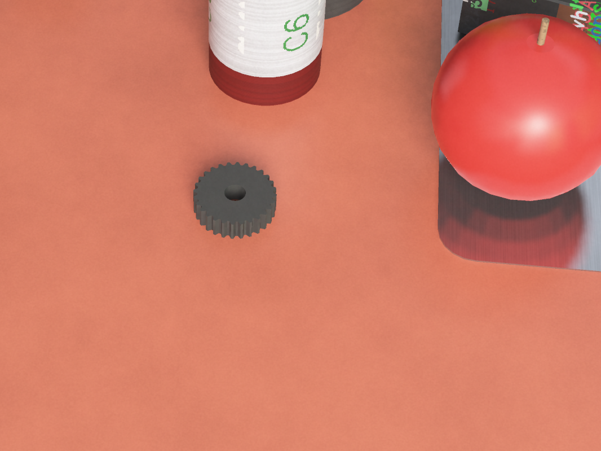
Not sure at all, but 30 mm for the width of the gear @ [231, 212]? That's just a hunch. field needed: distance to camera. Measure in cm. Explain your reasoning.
True size ≈ 2.9 cm
Edges: (193, 200), (275, 200)
Apparent size = 275 - 193 = 82 px
Focal length ≈ 1490 px
Depth = focal length · true size / apparent size = 1490 · 2.9 / 82 = 52.7 cm
